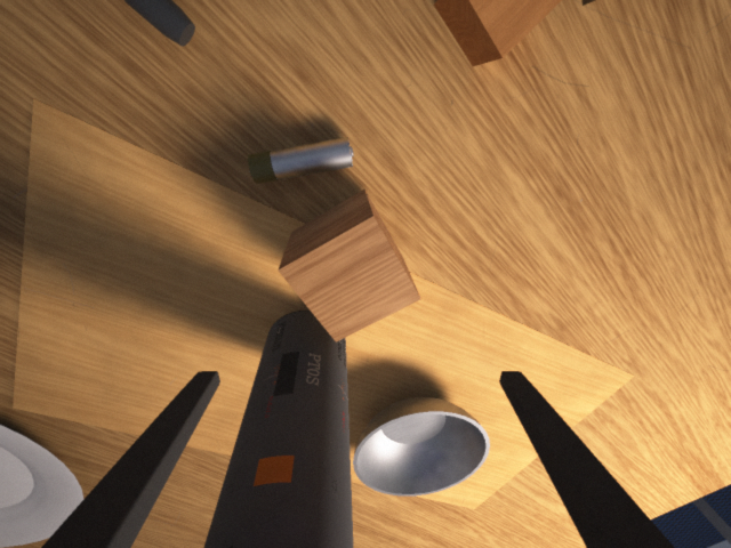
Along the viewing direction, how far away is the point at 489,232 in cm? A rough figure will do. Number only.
19
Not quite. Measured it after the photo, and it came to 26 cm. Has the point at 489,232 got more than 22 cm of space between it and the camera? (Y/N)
Y
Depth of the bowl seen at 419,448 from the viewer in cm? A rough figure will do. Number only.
38
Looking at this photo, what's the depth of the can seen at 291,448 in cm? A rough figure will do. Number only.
16
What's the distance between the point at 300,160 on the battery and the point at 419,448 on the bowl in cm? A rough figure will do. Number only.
35
